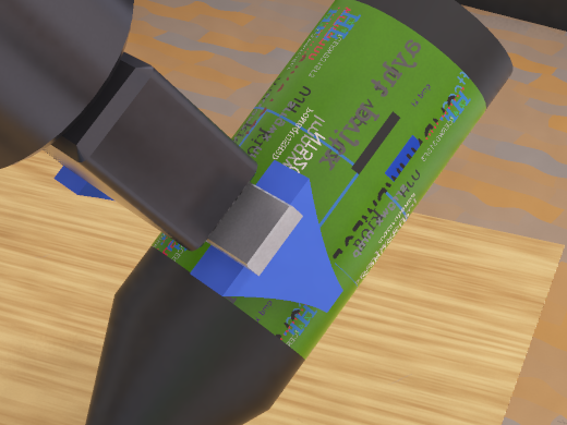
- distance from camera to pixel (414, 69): 0.39 m
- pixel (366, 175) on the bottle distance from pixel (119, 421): 0.103 m
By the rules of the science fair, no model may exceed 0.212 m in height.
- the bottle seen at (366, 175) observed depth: 0.389 m
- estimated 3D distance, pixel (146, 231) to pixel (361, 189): 0.243 m
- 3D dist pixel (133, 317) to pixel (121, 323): 0.006 m
